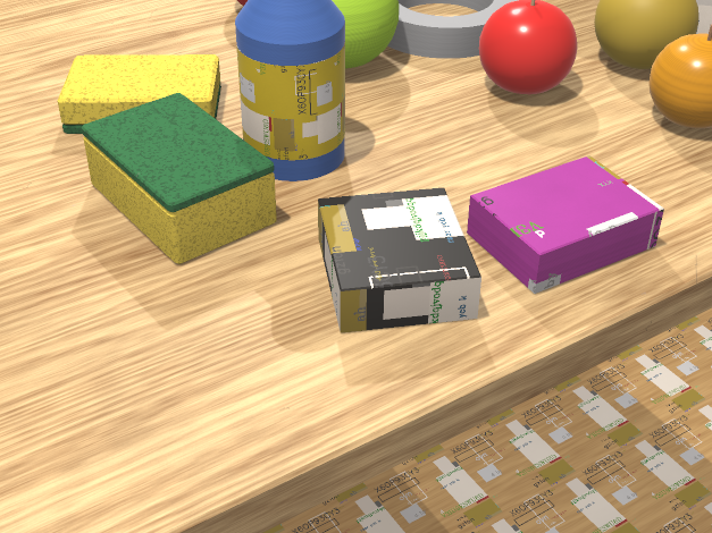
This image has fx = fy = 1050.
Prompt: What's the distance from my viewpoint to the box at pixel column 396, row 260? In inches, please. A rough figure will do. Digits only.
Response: 21

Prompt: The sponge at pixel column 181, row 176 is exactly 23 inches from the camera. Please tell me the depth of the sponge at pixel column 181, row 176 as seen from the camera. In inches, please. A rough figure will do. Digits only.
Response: 23

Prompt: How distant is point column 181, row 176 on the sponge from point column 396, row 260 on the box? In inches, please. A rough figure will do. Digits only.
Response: 5

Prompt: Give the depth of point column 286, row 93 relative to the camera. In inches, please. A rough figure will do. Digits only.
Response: 24

